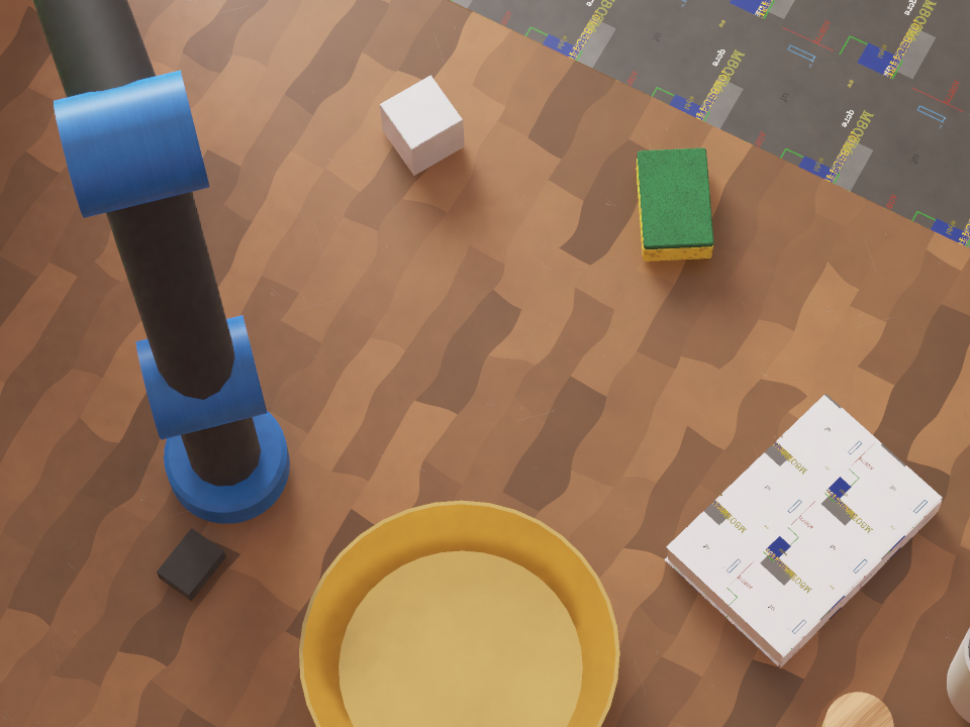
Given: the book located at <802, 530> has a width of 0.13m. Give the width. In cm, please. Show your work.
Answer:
Real size = 13.0 cm (given)
There's nothing to calculate: the width is 13.0 cm.
